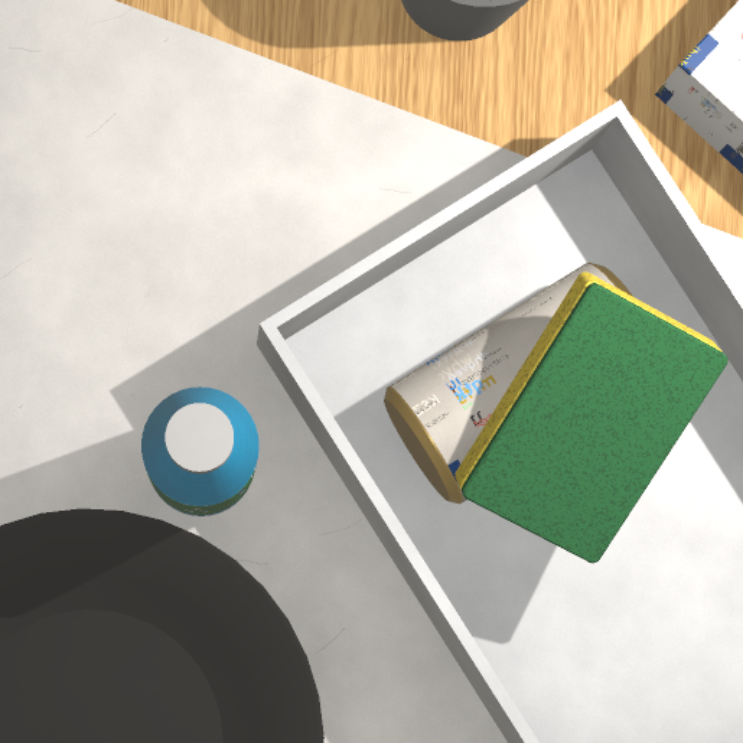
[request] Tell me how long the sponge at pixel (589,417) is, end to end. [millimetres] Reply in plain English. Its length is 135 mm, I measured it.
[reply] It's 135 mm, as stated.
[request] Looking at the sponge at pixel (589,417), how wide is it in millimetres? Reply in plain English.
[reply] 90 mm wide.
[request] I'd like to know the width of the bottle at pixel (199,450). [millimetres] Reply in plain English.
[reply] 60 mm wide.
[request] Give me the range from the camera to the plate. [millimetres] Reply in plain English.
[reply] It's 1288 mm away.
